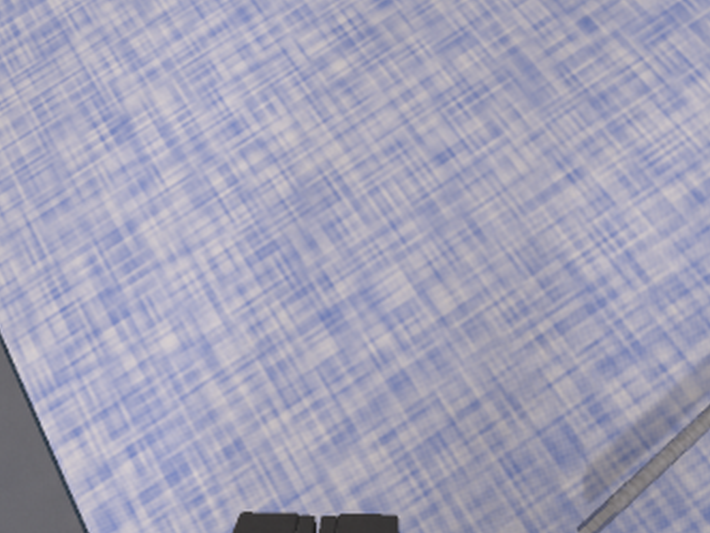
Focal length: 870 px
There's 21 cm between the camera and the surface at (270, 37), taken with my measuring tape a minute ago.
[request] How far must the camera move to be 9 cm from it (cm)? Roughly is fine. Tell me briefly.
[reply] It works out to 12 cm.
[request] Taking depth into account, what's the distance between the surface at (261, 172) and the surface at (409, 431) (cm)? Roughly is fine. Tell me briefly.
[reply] Measured point to point, the surface at (261, 172) and the surface at (409, 431) are 7 cm apart.
